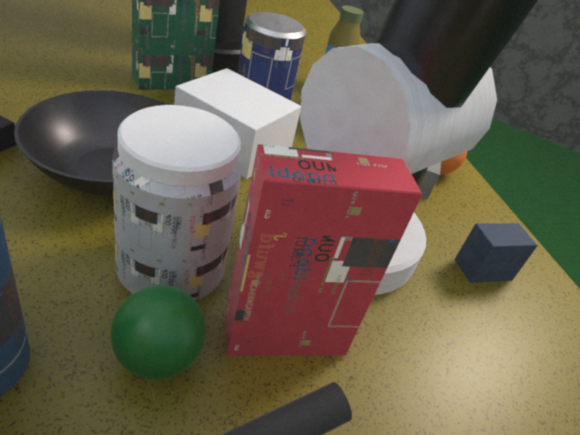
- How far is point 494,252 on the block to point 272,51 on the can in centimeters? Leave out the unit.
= 33
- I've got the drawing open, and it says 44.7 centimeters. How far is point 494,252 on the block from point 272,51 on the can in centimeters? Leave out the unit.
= 44.7
